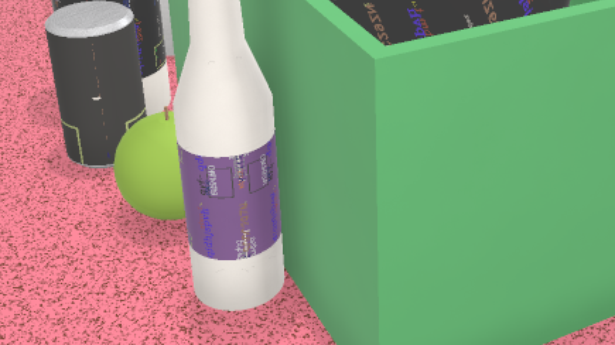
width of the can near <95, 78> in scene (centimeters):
6.3
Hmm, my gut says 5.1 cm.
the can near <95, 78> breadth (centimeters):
6.3
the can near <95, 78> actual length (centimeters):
13.3
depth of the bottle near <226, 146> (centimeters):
57.4
